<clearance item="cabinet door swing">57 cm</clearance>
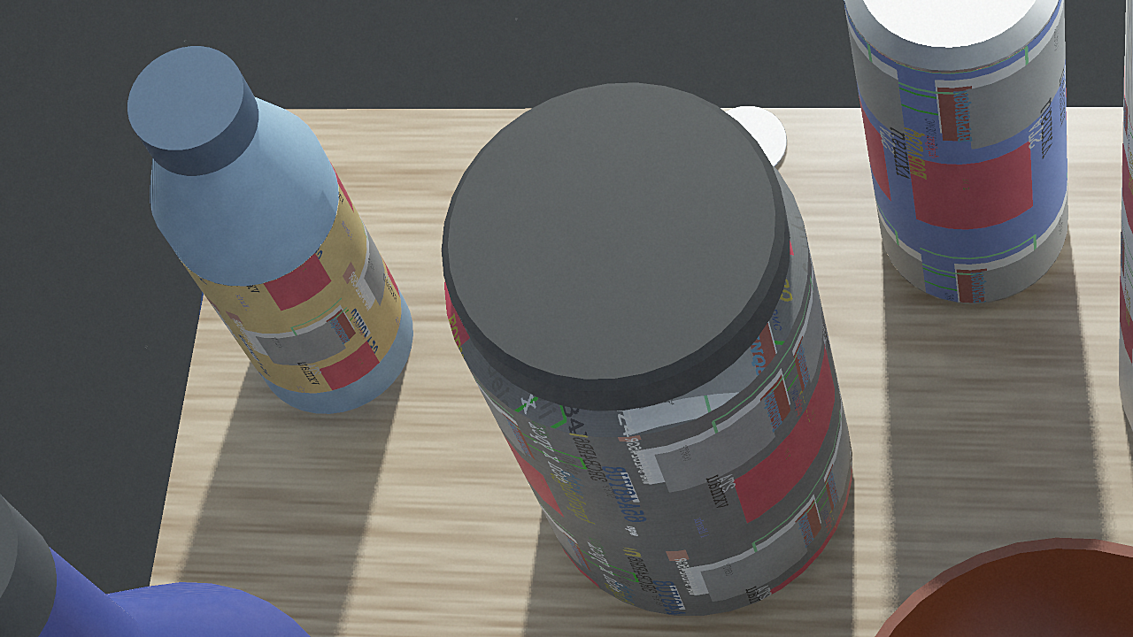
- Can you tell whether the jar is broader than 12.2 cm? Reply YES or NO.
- NO
